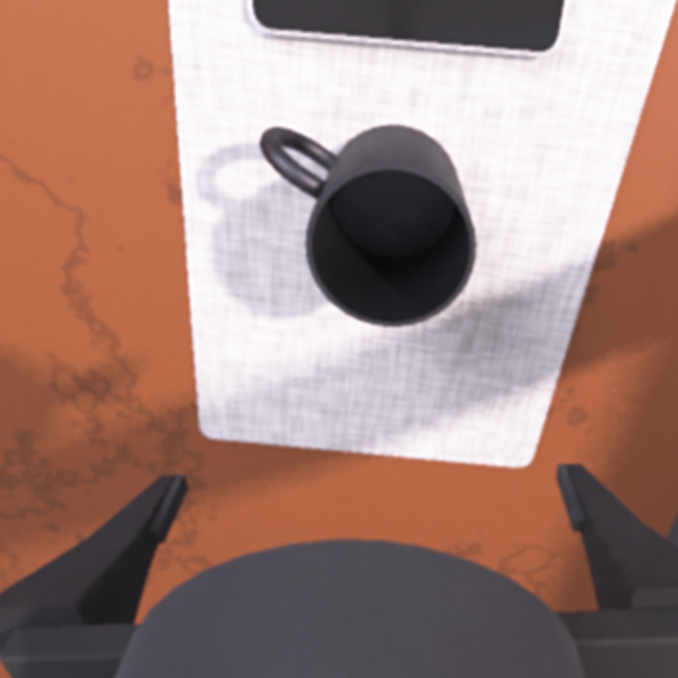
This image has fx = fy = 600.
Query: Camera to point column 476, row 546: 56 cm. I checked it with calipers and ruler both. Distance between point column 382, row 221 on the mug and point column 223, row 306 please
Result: roughly 13.6 cm
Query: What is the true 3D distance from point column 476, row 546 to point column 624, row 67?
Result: roughly 42.4 cm
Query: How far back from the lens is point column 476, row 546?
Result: 56 cm
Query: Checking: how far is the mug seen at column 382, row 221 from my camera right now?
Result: roughly 40.9 cm
